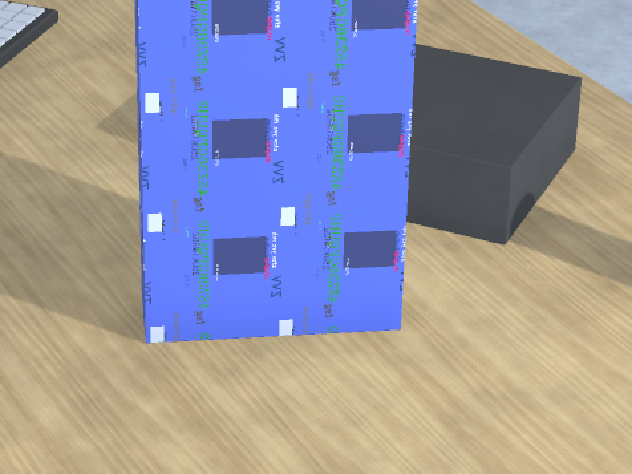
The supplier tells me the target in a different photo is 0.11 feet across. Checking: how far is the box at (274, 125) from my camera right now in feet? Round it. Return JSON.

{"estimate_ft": 4}

